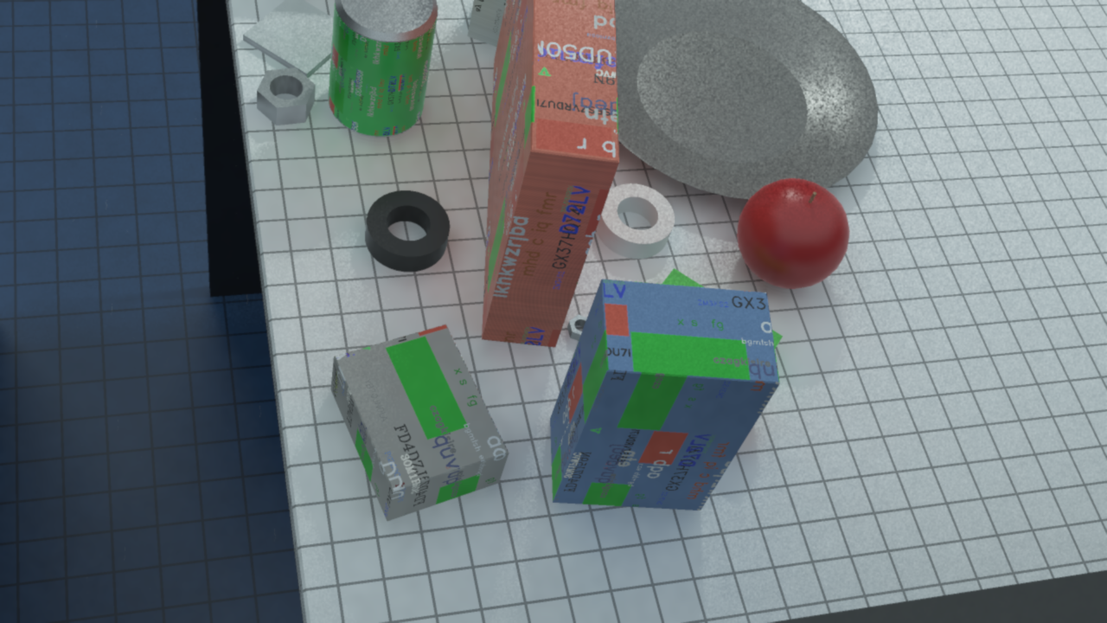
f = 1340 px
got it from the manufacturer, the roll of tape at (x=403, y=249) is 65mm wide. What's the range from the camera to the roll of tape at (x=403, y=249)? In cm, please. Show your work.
Physical size = 6.5 cm (as stated)
Edge pixels: (365, 222), (447, 239)
Apparent size = sqrt((447 - 365)**2 + (239 - 222)**2) = 84 px
Distance from the camera = focal length * physical size / apparent size = 1340 * 6.5 / 84 = 103.7 cm
